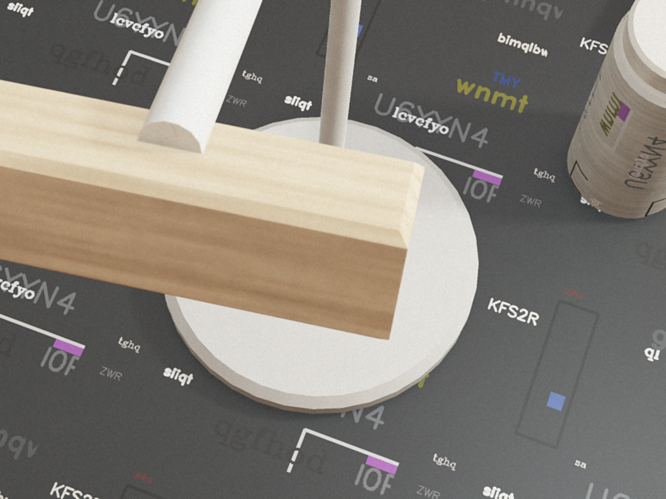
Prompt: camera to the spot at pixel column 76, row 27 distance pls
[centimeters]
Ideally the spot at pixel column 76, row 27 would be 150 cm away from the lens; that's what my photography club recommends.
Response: ~77.4 cm

